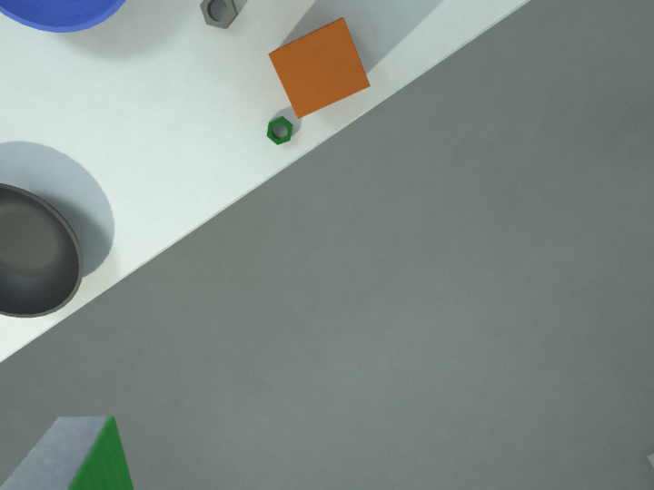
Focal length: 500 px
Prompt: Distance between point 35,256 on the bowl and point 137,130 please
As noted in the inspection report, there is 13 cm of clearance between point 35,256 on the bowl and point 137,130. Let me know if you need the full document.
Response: Straight-line distance, point 35,256 on the bowl to point 137,130: 13 cm.

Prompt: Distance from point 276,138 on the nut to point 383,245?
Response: Measured point to point, point 276,138 on the nut and point 383,245 are 88.3 cm apart.

